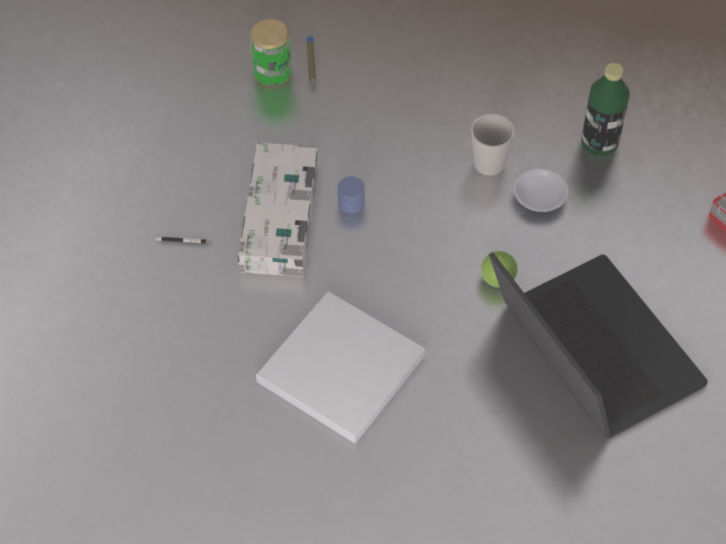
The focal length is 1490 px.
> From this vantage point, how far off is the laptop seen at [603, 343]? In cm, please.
Maybe 248 cm.
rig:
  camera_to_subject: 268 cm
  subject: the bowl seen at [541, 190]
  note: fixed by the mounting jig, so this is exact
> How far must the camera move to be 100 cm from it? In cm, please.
That would be 168 cm.
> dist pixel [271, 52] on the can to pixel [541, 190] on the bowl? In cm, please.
Straight line: 56 cm.
